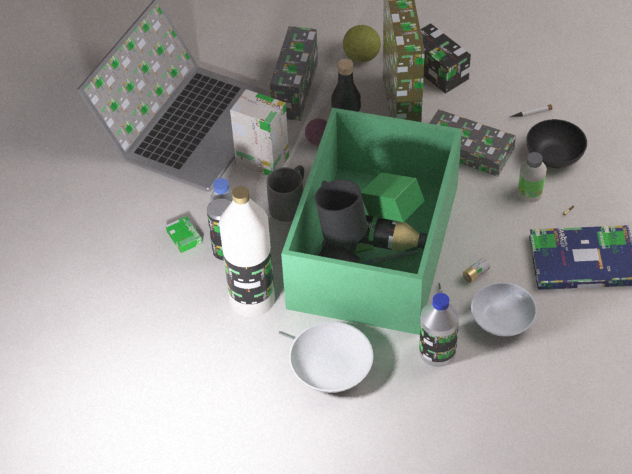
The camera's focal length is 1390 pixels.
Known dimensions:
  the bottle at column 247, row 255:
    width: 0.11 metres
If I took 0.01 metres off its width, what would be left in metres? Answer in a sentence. That would be 0.1 metres.
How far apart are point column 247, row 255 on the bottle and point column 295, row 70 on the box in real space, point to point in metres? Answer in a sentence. It comes to 0.74 metres.
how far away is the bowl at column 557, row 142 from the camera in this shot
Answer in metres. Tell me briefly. 3.7 metres from the camera.
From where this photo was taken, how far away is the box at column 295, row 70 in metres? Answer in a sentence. It's 3.73 metres away.
